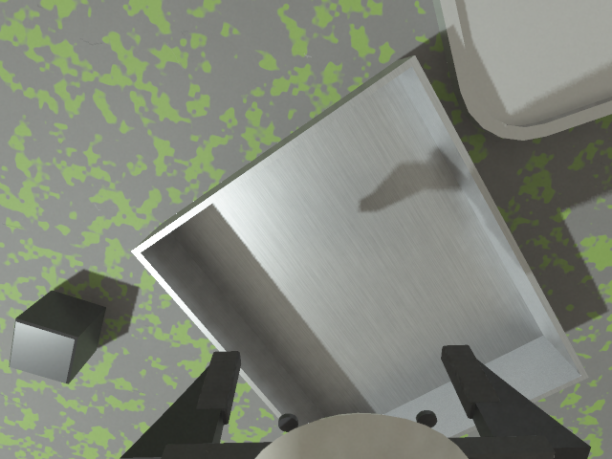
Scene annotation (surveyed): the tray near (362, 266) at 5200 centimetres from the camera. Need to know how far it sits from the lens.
That 5200 centimetres doesn't fit this picture. I'd estimate 23.2 centimetres.

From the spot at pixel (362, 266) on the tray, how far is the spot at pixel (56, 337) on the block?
approx 17.1 centimetres

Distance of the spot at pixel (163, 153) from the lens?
21.5 centimetres, roughly.

